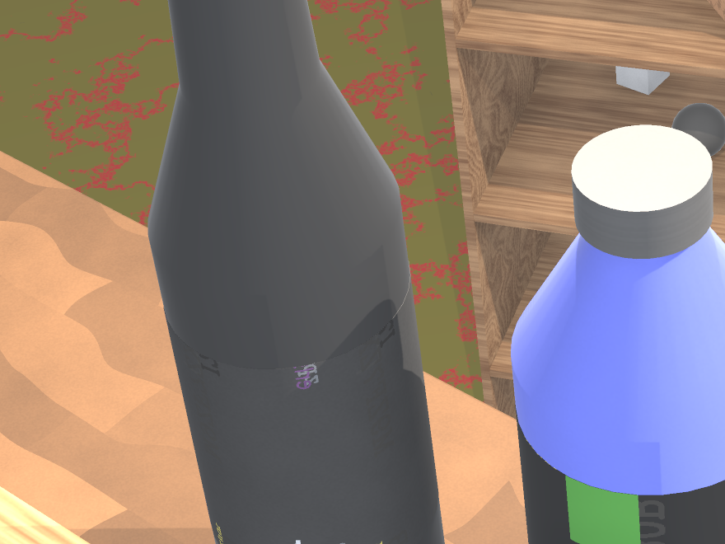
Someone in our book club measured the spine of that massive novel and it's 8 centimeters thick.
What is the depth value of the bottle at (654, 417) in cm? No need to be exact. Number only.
52
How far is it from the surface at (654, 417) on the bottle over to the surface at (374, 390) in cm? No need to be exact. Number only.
8
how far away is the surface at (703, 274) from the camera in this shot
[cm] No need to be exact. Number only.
52
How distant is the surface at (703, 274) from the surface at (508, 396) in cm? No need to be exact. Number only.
134
